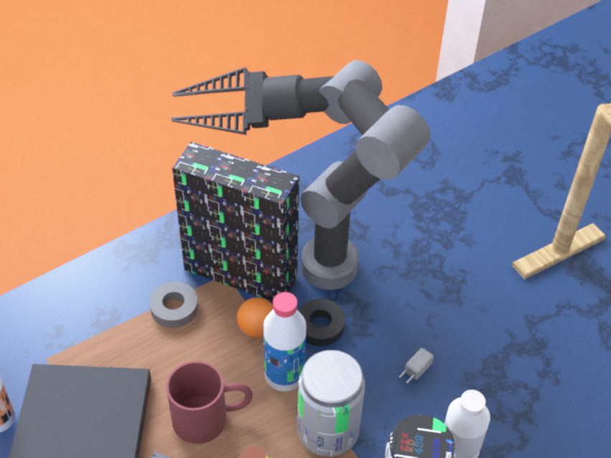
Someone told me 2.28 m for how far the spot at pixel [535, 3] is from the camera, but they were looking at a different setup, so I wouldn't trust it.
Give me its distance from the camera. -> ~2.26 m
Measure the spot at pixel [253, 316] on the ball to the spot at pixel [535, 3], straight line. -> ~1.25 m
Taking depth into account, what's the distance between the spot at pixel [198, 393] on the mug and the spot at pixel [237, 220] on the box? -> ~0.24 m
